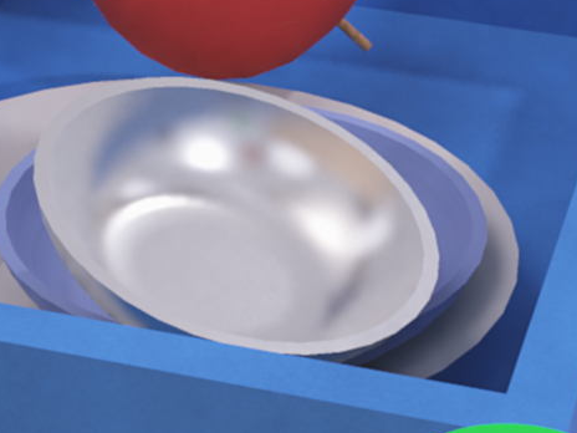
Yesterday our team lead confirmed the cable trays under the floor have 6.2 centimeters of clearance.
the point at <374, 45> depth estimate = 64.8 centimeters
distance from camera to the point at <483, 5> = 65.9 centimeters
